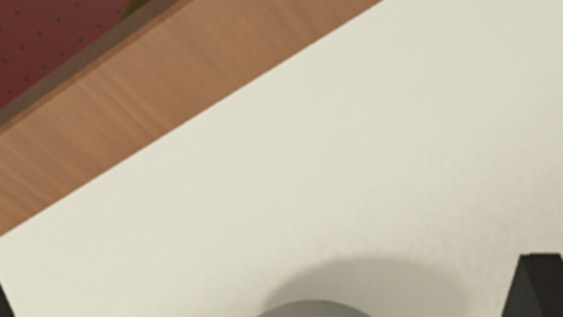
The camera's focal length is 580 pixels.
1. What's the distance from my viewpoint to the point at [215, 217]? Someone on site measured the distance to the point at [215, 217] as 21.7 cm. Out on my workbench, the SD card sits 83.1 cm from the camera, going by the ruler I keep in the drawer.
Depth: 21.7 cm.
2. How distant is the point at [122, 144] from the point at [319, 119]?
It comes to 6.7 cm.
